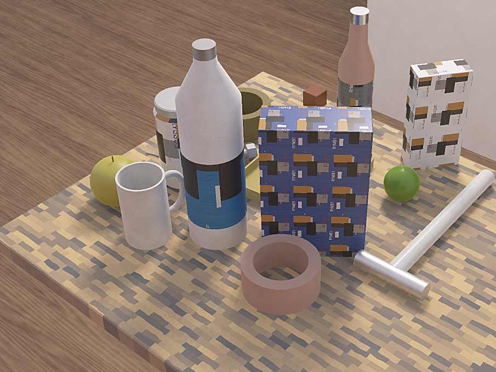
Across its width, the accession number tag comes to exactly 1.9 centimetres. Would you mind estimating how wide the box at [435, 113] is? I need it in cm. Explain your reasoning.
Depth: about 126.0 cm
Edges: (406, 111), (466, 117)
Apparent size = sqrt((466 - 406)^2 + (117 - 111)^2) = 60 px
Focal length: about 800 px
Real size = depth * apparent size / focal length = 126.0 * 60 / 800 = 9.4 cm
